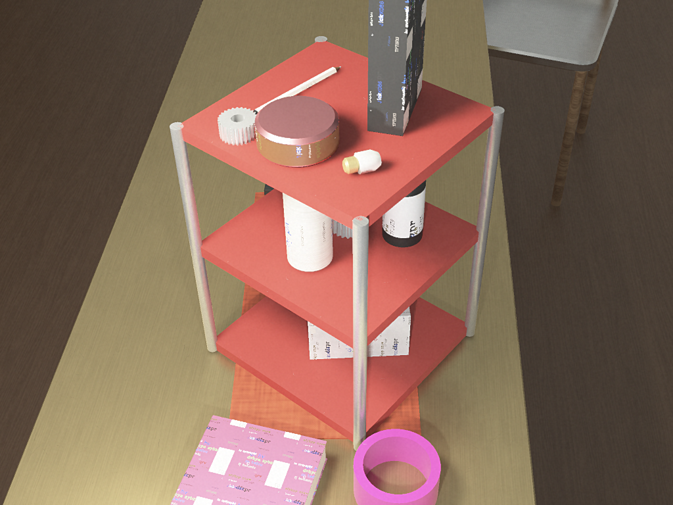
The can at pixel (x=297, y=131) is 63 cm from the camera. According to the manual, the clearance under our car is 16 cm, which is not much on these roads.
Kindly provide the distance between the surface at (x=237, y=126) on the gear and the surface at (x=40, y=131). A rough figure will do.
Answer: 153 cm.
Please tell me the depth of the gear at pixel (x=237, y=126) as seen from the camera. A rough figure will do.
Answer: 66 cm.
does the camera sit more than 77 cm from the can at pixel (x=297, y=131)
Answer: No.
